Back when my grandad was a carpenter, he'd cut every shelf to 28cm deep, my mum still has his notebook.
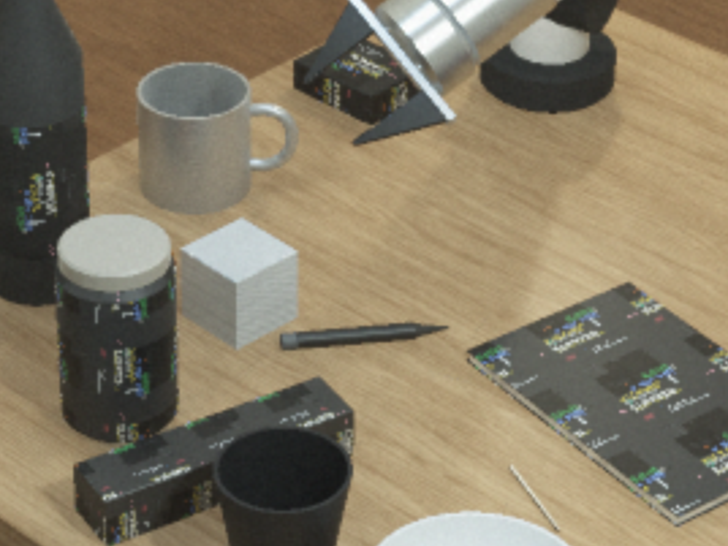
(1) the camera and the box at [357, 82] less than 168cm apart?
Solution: No.
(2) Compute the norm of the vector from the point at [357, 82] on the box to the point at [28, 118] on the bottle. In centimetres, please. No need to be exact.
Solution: ~38cm.
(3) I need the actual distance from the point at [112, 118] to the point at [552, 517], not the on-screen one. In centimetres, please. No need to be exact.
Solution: ~166cm.
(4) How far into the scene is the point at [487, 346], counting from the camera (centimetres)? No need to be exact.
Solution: ~185cm.
